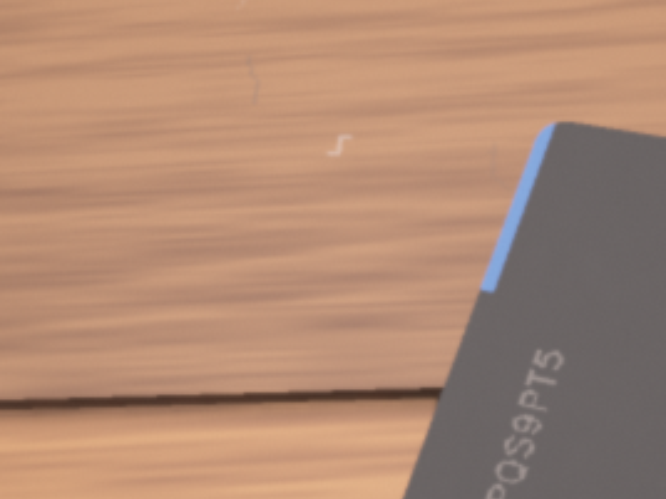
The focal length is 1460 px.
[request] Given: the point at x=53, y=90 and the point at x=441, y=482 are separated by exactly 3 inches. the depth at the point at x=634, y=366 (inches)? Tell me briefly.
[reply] 5.7 inches.
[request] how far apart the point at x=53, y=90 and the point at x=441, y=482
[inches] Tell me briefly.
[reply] I get 3 inches.
